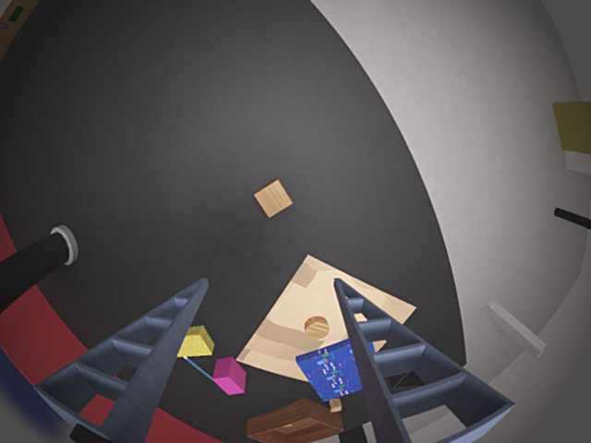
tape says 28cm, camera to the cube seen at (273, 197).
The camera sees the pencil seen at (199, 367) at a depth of 39.4cm.
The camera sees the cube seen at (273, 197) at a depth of 28cm.
